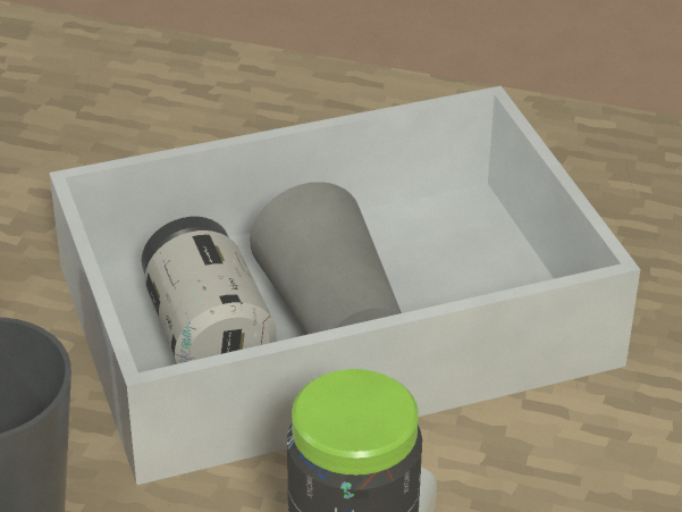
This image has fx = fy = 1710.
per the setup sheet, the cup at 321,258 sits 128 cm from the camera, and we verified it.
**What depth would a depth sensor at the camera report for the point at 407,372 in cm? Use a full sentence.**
The scene depth at the point at 407,372 is 124.1 cm.

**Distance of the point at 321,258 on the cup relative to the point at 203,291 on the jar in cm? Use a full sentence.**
The straight-line distance between the point at 203,291 on the jar and the point at 321,258 on the cup is 9.3 cm.

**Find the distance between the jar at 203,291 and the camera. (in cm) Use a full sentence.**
The jar at 203,291 is at a depth of 125.8 cm.

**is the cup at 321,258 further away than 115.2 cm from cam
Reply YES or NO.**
YES

